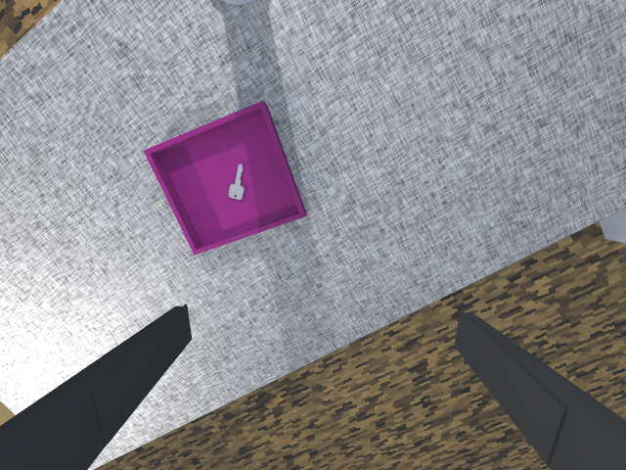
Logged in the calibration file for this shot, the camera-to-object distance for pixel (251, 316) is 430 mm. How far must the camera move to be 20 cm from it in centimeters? That comes to 23 cm.
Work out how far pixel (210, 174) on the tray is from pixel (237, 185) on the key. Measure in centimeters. 4.5 cm
